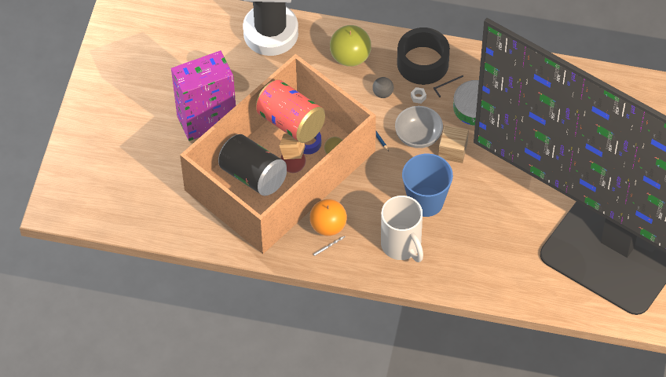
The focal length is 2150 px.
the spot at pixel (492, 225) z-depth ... 3.89 m
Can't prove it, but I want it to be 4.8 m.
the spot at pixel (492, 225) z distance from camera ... 3.89 m
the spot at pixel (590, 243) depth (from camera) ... 3.86 m
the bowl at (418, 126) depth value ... 4 m
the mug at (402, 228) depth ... 3.88 m
